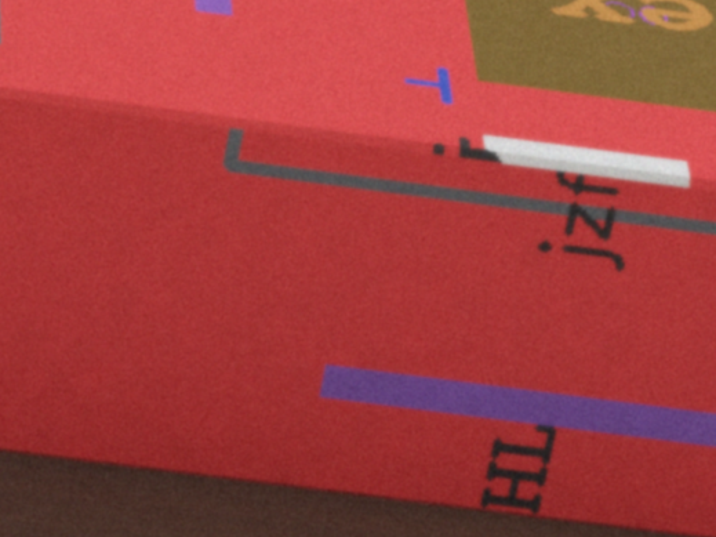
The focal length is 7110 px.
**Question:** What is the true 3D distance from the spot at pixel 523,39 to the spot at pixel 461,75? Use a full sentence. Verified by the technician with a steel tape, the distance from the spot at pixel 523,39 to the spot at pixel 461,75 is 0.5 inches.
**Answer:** Measured point to point, the spot at pixel 523,39 and the spot at pixel 461,75 are 0.5 inches apart.

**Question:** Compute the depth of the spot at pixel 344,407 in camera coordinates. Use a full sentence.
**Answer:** The depth at the spot at pixel 344,407 is 28.8 inches.

